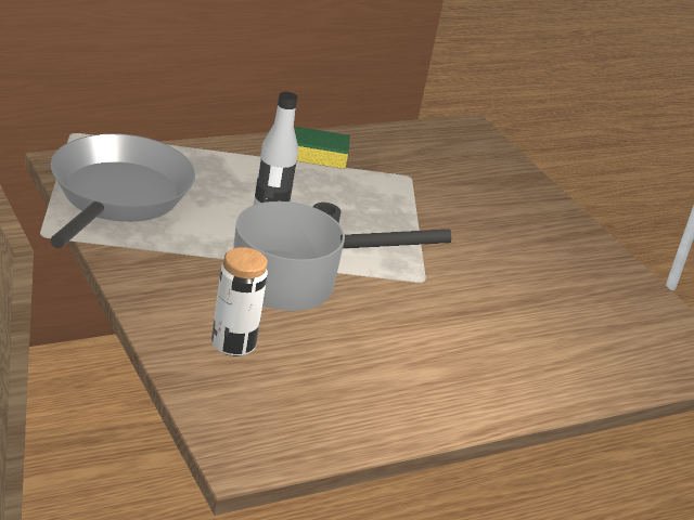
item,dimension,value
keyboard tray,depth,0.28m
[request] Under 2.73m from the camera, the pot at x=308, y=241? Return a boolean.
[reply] true
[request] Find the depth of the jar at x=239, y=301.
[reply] 1.92m
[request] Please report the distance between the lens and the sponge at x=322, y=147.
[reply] 2.48m
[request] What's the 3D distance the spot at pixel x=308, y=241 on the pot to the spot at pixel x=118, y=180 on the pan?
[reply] 0.36m
